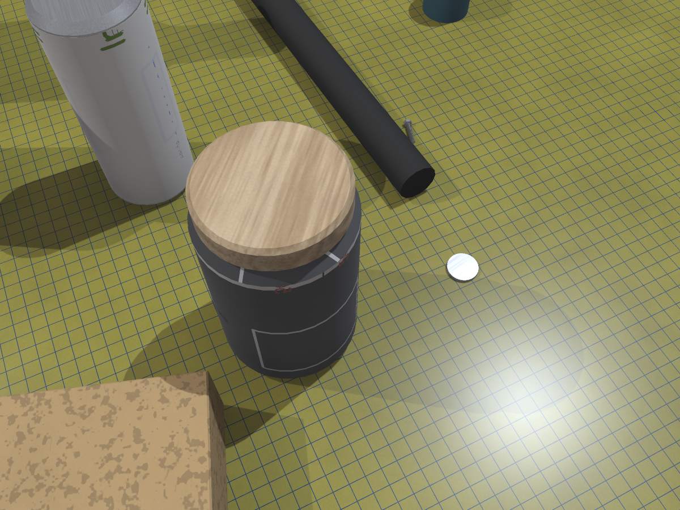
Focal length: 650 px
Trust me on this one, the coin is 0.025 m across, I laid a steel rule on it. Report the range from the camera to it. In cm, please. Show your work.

True size ≈ 2.5 cm (given)
Endpoints: (446, 267), (478, 267)
Apparent size = 478 − 446 = 32 px
Distance = focal length × true size ÷ apparent size = 650 × 2.5 ÷ 32 = 50.8 cm
